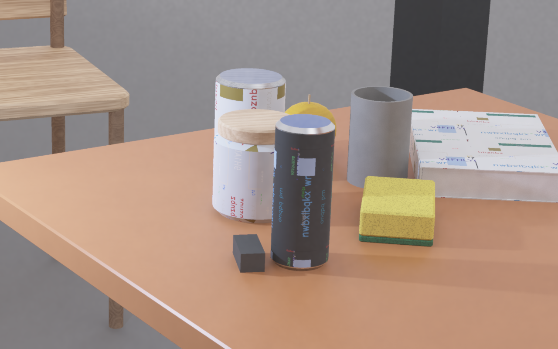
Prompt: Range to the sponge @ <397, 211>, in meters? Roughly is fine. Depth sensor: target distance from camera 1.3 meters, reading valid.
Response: 1.3 meters

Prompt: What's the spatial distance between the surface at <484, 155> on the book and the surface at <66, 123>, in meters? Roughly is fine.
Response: around 2.5 meters

